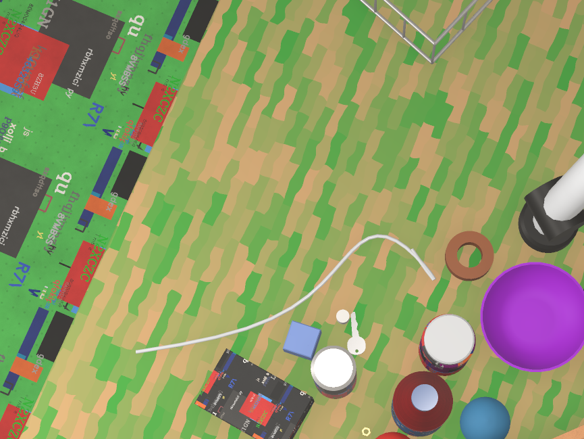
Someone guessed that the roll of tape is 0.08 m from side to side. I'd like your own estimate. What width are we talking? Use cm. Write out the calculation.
Distance ≈ 198.3 cm
Opposite edges: (447, 245), (490, 266)
Apparent size = √((490 - 447)² + (266 - 245)²) = 48 px
Focal length ≈ 1590 px
Physical size = distance × apparent size / focal length = 198.3 × 48 / 1590 = 6.0 cm
